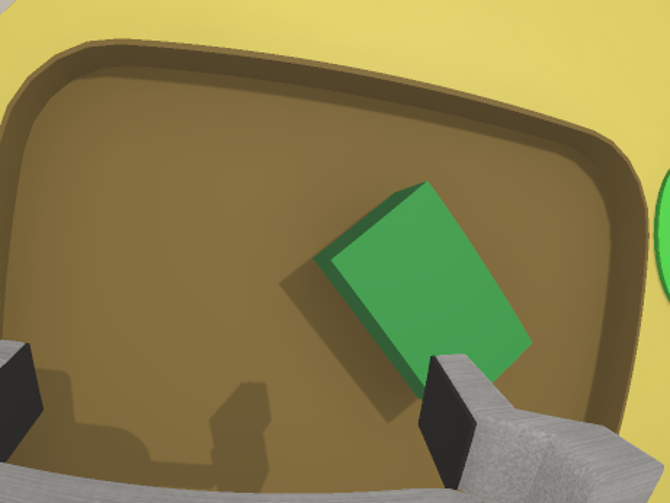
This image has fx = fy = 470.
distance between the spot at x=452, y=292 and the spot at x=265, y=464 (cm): 10
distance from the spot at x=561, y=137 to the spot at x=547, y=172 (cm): 2
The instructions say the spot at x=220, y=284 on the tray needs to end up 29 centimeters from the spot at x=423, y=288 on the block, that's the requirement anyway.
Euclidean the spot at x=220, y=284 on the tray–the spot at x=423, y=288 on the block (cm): 8
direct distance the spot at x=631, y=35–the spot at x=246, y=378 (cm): 29
